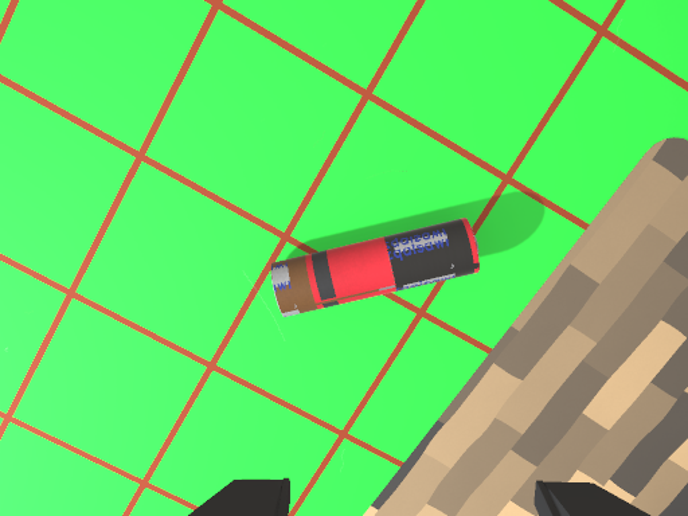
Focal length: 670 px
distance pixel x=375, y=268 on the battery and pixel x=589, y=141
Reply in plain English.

The direct distance between pixel x=375, y=268 on the battery and pixel x=589, y=141 works out to 8.2 centimetres.

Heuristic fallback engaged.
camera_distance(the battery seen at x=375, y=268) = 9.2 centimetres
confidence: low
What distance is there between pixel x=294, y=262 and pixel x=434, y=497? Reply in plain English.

In the real scene, pixel x=294, y=262 and pixel x=434, y=497 are separated by 10.7 centimetres, point to point.

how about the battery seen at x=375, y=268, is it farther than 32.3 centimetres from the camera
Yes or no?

No.

